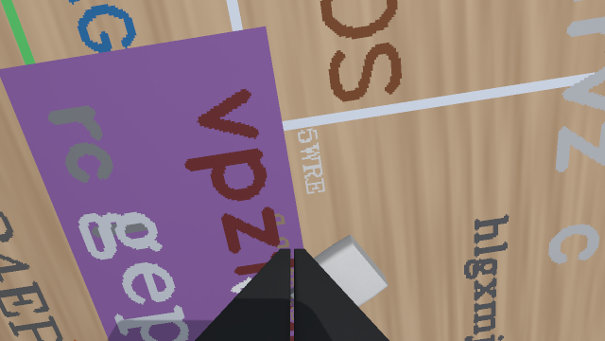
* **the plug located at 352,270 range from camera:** 11 centimeters
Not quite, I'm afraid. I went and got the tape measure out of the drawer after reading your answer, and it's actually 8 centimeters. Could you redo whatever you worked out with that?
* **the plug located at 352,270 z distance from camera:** 8 centimeters
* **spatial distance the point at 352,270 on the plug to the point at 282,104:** 4 centimeters
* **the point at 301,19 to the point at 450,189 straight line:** 5 centimeters
